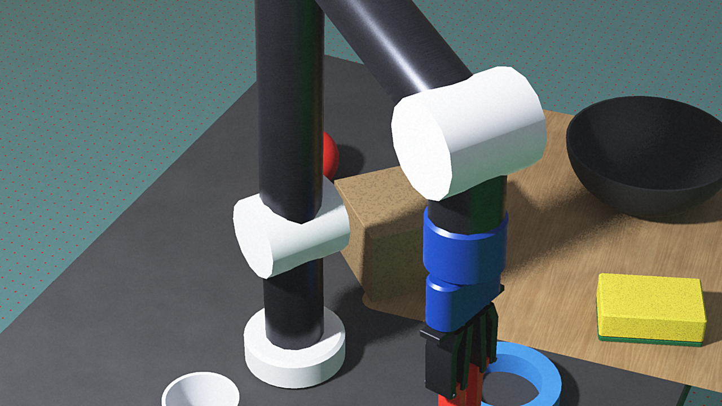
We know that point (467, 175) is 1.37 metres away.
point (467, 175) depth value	1.37 metres
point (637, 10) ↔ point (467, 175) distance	3.79 metres
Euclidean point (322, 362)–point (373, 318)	0.15 metres
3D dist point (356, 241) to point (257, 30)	0.49 metres
